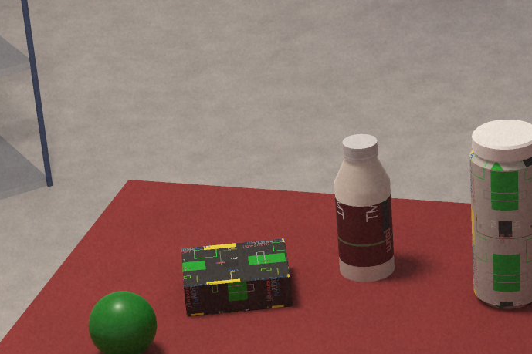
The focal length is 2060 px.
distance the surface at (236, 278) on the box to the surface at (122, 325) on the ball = 13 centimetres
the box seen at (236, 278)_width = 9 centimetres
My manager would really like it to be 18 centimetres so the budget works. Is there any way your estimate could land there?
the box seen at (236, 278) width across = 9 centimetres
